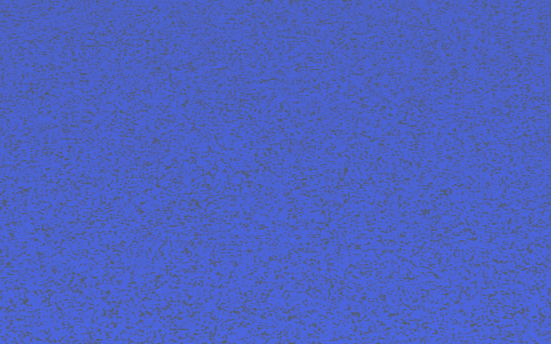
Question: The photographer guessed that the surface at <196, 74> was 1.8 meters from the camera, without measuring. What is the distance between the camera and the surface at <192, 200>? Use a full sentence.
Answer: The surface at <192, 200> sits 2.37 meters from the camera.

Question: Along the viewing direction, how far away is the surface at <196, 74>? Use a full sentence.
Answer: The camera sees the surface at <196, 74> at a depth of 2.6 meters.

